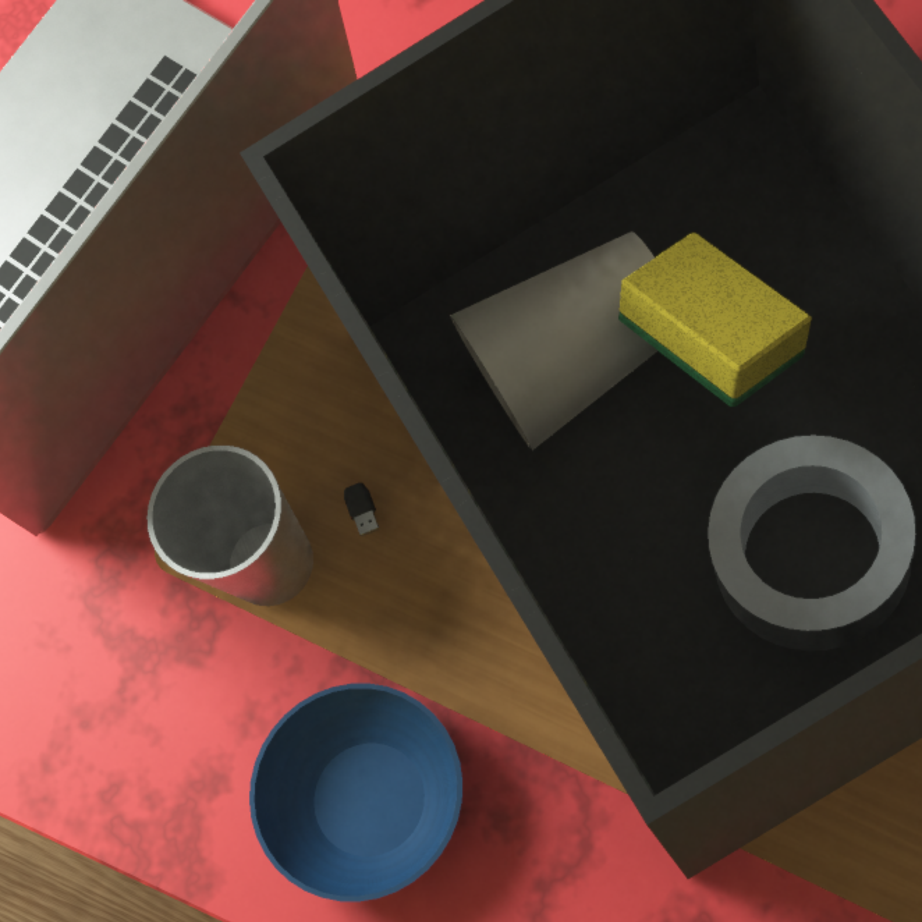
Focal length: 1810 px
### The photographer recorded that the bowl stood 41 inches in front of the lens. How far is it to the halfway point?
20.5 inches.

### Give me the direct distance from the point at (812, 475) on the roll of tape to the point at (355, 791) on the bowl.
12.4 inches.

